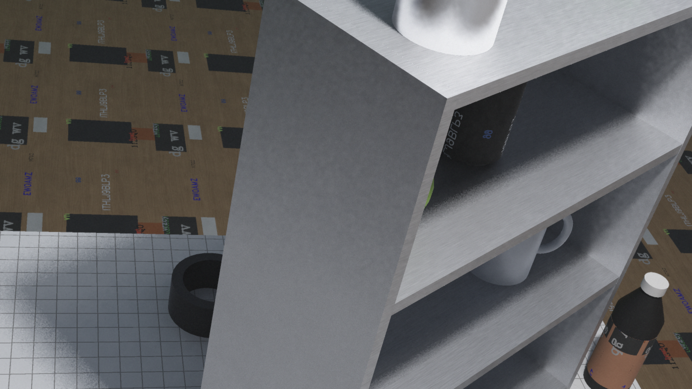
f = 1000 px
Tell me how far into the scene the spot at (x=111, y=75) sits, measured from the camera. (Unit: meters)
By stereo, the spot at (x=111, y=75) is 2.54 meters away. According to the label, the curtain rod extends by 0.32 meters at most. No need to estimate: it's 2.54 meters.
